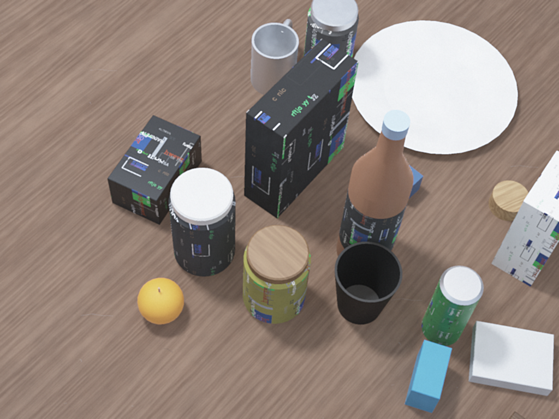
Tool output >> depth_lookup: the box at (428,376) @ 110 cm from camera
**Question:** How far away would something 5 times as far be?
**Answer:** It works out to 550 cm.

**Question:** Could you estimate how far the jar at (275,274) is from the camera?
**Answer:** The jar at (275,274) has a depth from the camera of 107.9 cm.

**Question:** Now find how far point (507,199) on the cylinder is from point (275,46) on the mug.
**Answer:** Taking depth into account, point (275,46) on the mug and point (507,199) on the cylinder are 40.1 cm apart.

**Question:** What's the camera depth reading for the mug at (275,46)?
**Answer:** The depth of the mug at (275,46) is 136.7 cm.

